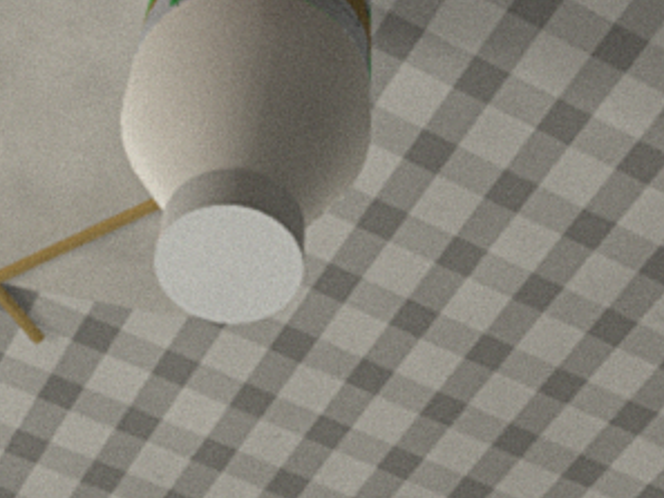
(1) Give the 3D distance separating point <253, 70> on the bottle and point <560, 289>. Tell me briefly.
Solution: About 0.22 metres apart.
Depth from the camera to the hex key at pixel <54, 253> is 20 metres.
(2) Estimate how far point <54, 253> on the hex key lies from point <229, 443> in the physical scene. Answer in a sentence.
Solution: It comes to 0.11 metres.
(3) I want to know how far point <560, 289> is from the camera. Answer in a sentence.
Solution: It's about 0.52 metres away.
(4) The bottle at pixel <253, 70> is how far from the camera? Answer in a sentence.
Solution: The camera is 0.33 metres from the bottle at pixel <253, 70>.
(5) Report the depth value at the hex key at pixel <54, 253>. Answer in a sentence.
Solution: That 20 metres doesn't fit this picture. I'd estimate 0.51 metres.
